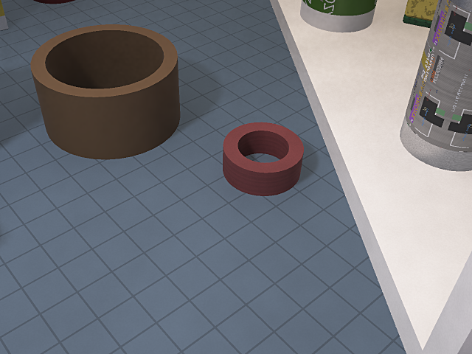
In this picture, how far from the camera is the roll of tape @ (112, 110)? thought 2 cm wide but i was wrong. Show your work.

Physical size: about 8.9 cm
Opposite edges: (38, 100), (178, 83)
Size in the image = sqrt((178 - 38)^2 + (100 - 83)^2) = 141 px
Focal length: about 540 px
Depth = focal length * physical size / size in the image = 540 * 8.9 / 141 = 34.1 cm
